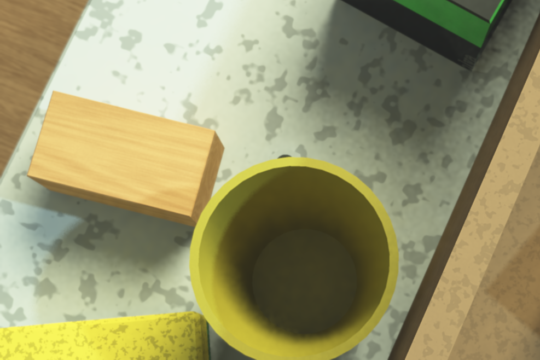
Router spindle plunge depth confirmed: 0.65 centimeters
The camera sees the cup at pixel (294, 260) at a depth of 46 centimeters.
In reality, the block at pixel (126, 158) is 3.9 centimeters wide.
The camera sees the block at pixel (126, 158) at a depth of 43.6 centimeters.
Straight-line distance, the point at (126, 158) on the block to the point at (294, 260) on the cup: 7.9 centimeters.
